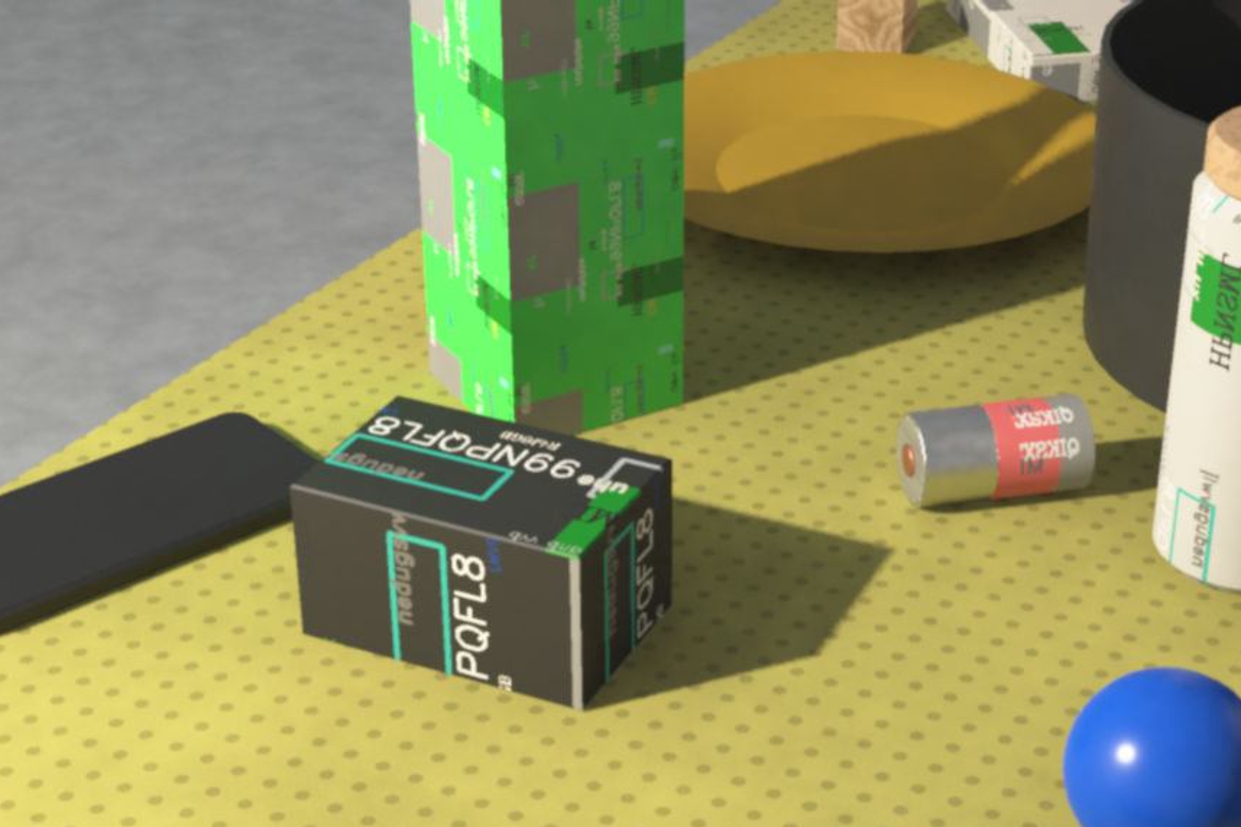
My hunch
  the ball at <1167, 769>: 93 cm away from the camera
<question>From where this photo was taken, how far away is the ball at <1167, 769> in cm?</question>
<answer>around 67.2 cm</answer>
